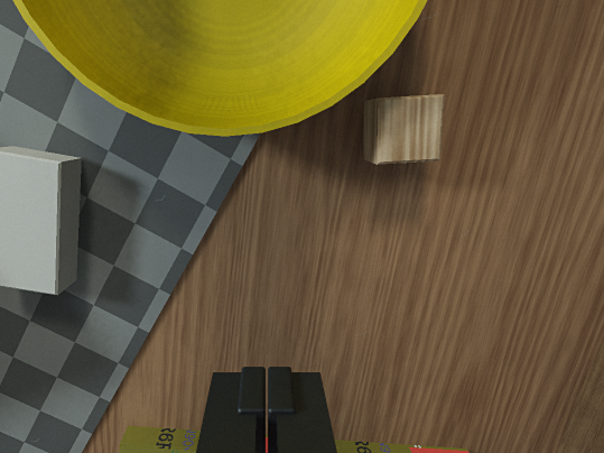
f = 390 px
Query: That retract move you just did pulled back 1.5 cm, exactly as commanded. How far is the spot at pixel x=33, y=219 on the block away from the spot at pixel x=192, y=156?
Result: ~8 cm
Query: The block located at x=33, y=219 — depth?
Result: ~18 cm
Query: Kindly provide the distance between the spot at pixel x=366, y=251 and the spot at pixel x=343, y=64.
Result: ~10 cm
